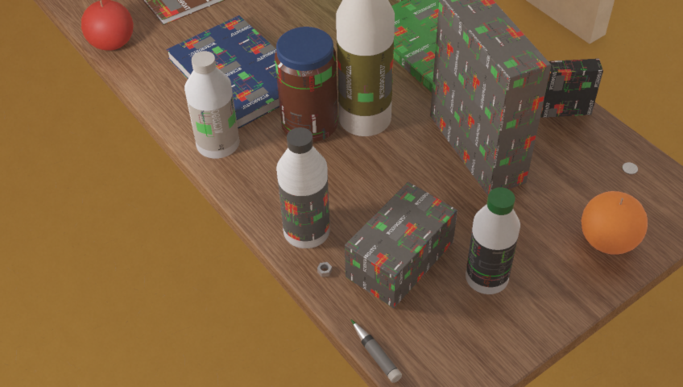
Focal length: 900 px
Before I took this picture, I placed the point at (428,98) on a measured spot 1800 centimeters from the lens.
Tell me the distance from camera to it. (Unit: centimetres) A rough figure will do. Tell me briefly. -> It looks closer to 133 centimeters, so I'd double-check that 1800 centimeters.
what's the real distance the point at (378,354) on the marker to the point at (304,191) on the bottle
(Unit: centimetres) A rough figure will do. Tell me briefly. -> The distance is about 21 centimeters.
